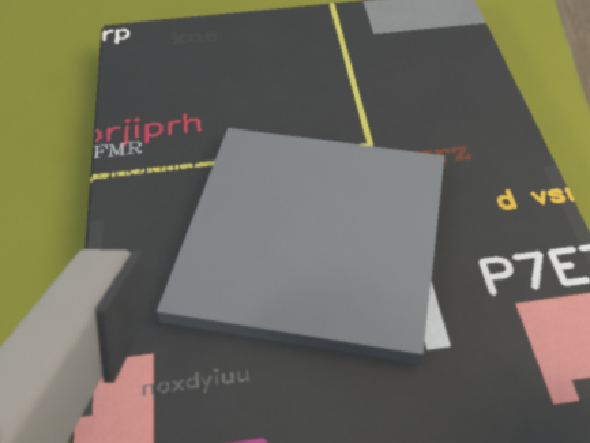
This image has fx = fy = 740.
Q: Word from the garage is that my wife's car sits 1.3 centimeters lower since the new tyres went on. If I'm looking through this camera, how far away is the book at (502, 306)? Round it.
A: 17 centimeters.
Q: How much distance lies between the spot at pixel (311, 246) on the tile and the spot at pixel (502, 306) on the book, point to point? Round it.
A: 5 centimeters.
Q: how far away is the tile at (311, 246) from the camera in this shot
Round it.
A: 17 centimeters.
